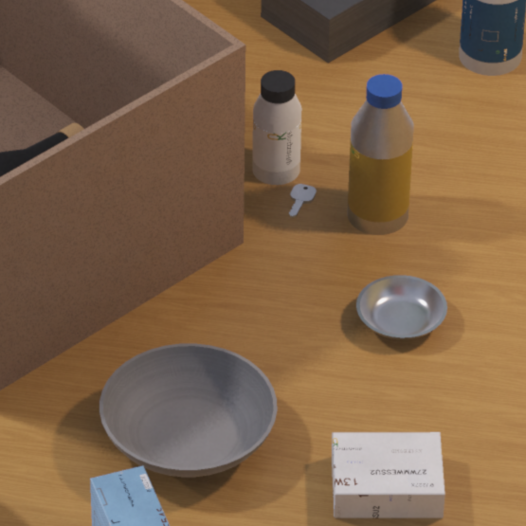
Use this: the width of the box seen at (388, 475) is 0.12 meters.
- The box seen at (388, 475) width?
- 0.12 meters
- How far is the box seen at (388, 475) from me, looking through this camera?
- It's 3.55 meters away.
